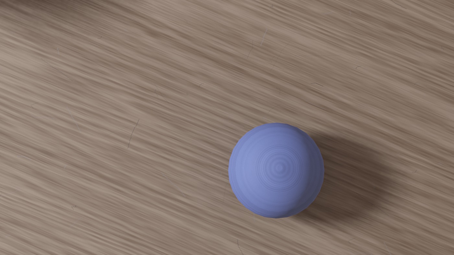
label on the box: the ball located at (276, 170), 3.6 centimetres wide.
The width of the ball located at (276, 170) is 3.6 centimetres.
